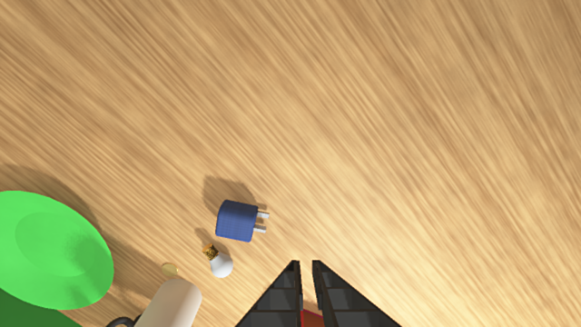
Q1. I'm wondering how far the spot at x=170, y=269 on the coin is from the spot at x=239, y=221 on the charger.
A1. They're about 6.5in apart.

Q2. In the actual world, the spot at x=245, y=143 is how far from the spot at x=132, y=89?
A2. It's about 5.7in.

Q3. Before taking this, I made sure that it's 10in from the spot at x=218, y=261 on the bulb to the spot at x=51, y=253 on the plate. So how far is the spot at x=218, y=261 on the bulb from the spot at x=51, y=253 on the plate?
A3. 10in

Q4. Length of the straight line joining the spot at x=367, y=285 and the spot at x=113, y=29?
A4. It comes to 18.3in.

